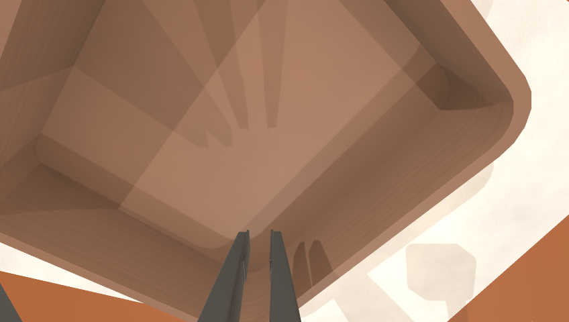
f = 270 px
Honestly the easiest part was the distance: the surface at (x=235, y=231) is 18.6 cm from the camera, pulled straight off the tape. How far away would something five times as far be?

93 cm.

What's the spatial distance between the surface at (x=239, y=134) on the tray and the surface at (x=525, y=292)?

27.6 cm.

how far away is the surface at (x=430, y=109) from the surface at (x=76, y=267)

20.3 cm.

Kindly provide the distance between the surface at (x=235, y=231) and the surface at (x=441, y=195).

12.6 cm.

